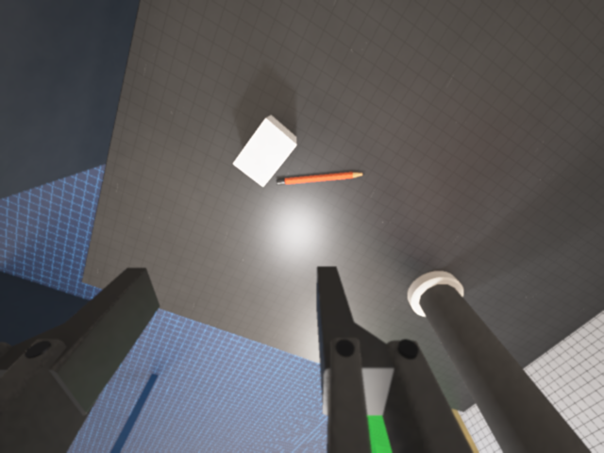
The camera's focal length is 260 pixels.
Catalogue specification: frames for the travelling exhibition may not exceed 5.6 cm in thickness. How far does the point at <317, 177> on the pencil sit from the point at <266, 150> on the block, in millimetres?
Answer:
97 mm.
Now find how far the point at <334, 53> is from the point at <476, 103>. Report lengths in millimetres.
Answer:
192 mm.
